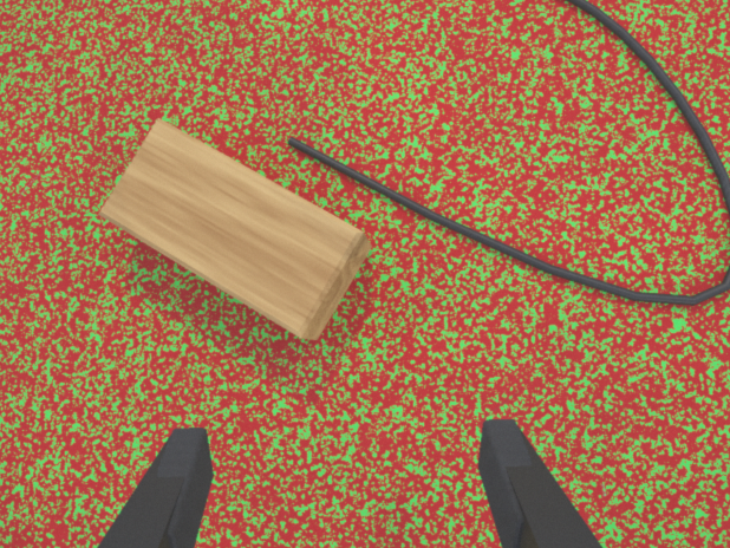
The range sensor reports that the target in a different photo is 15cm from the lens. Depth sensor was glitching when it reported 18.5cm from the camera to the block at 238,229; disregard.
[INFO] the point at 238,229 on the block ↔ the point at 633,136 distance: 13.7cm.
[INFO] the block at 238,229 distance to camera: 17.5cm.
